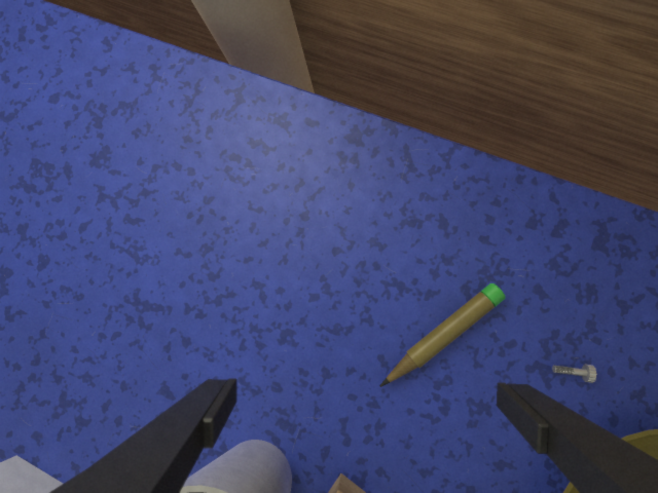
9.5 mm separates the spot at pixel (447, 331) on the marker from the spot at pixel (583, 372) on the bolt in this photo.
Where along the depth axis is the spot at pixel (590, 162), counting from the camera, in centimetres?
51.6 cm.
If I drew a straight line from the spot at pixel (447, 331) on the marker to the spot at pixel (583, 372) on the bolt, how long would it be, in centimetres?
That 9.5 mm doesn't fit this picture. I'd estimate 9.5 cm.
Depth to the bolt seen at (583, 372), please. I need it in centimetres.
28.4 cm.
